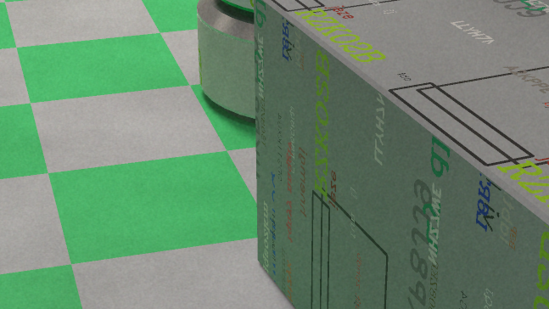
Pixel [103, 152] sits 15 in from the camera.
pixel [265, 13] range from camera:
11 in
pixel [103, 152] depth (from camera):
15 in
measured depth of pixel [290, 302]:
12 in
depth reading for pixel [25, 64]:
18 in
